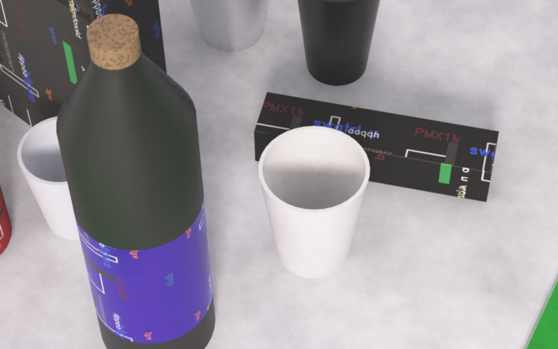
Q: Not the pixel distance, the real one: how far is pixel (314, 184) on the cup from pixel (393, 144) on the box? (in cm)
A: 7.8
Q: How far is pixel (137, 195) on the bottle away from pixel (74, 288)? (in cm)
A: 23.7
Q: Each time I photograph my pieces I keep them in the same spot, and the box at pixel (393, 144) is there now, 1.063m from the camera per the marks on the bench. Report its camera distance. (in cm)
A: 106.3
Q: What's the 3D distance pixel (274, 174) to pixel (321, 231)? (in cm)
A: 6.5
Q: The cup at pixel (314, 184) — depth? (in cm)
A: 103.4
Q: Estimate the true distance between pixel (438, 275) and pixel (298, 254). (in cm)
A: 11.5
